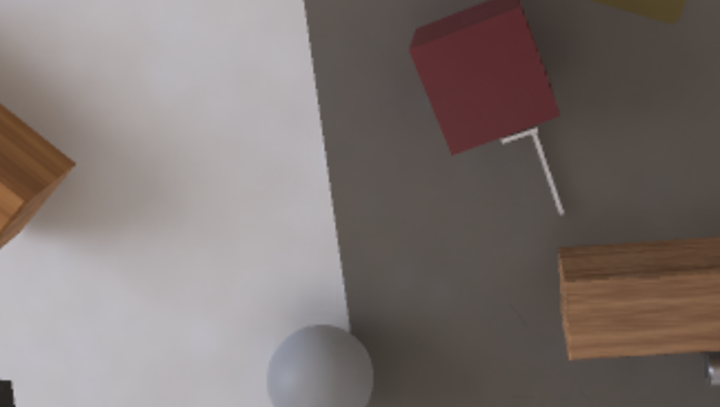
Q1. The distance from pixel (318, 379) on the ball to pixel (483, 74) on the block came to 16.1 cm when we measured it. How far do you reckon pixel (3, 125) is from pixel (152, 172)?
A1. 6.9 cm

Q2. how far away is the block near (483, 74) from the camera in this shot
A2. 37.7 cm

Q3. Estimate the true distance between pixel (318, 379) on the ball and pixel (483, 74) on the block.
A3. 16.1 cm

